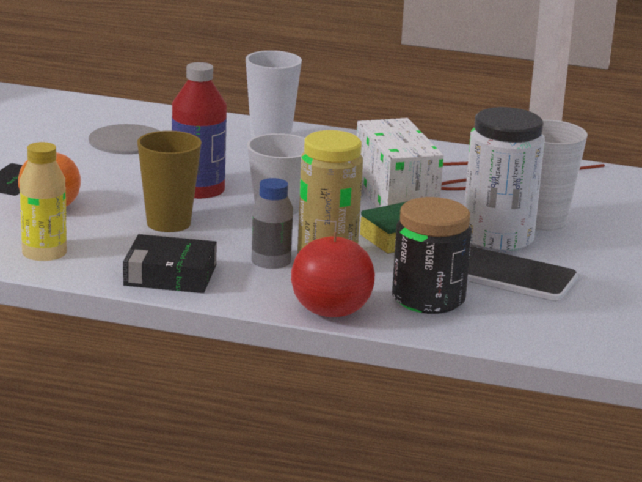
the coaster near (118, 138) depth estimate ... 208 cm
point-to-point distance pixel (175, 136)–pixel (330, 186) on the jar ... 23 cm
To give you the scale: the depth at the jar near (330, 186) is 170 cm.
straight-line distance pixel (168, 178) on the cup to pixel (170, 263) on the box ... 14 cm
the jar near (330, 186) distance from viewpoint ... 170 cm
